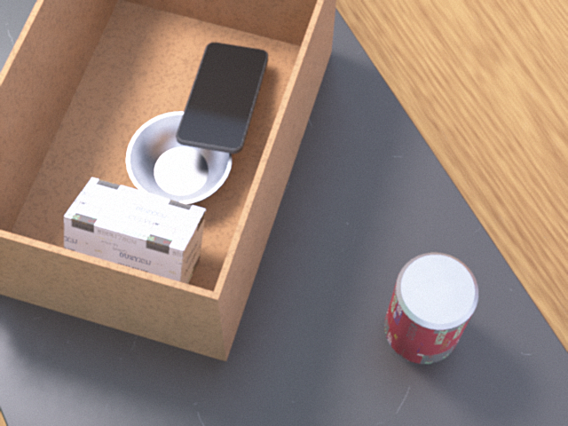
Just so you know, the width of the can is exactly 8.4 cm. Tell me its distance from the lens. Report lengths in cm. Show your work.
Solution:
Physical size = 8.4 cm, as given
Opposite edges: (394, 290), (465, 326)
Size in the image = sqrt((465 - 394)^2 + (326 - 290)^2) = 80 px
Focal length: about 1010 px
Distance from the camera = focal length * physical size / size in the image = 1010 * 8.4 / 80 = 106.0 cm
